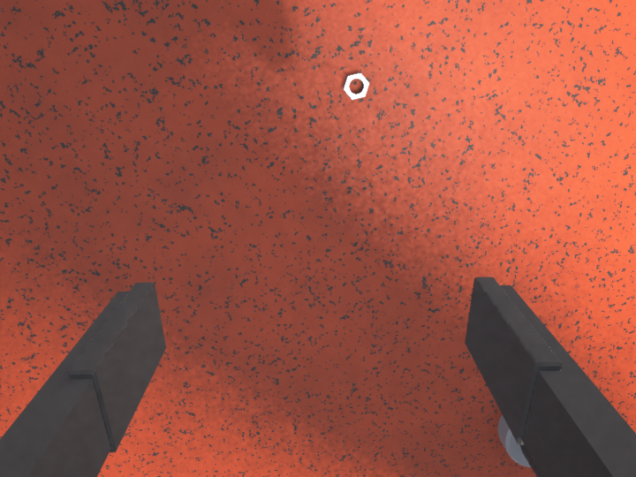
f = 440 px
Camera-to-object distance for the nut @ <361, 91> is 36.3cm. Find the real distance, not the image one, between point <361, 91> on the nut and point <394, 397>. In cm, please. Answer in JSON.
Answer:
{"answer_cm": 33.1}
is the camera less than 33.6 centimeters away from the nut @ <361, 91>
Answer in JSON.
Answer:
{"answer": false}
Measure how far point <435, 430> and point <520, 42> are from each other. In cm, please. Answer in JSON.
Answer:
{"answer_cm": 41.9}
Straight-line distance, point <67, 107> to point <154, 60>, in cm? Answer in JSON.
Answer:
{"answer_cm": 8.2}
